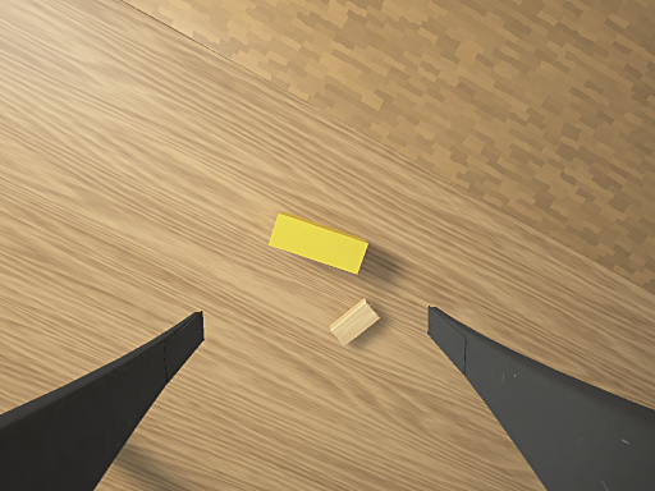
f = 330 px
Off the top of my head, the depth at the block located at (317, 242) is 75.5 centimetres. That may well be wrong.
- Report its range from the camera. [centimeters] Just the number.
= 42.5
